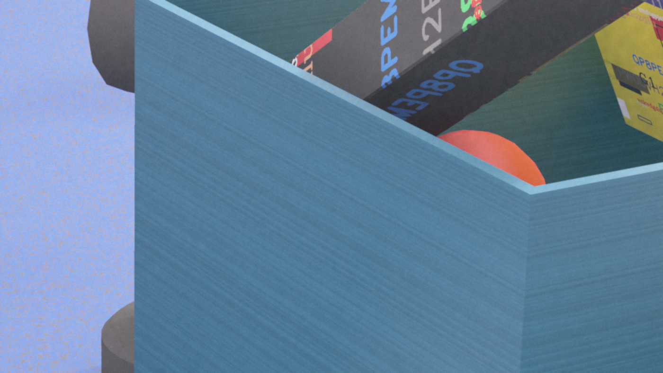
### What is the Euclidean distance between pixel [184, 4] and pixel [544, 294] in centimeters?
25.6 cm

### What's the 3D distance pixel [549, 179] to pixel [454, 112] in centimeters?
19.4 cm

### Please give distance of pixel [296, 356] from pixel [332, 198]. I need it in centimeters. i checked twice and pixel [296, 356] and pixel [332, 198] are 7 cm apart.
7 cm

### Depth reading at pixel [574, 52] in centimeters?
106.9 cm

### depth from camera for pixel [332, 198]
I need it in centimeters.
84.6 cm

